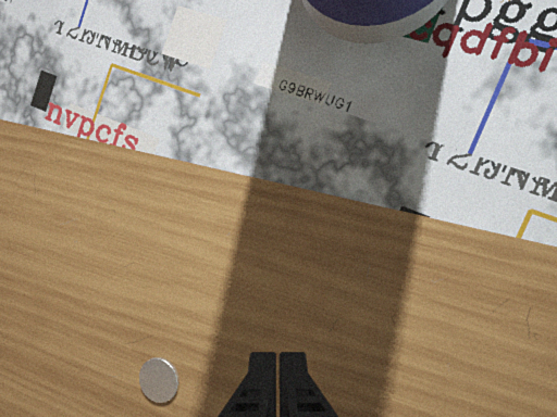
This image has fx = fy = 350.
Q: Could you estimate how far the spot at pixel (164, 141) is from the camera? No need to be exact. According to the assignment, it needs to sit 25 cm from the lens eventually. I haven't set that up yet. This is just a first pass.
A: It's roughly 17 cm from the lens.
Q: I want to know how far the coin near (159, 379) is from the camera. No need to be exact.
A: The depth is 17 cm.
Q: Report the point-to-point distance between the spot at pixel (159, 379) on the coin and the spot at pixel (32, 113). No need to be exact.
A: I get 16 cm.
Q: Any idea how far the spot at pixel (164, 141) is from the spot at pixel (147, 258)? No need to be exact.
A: That's roughly 6 cm.
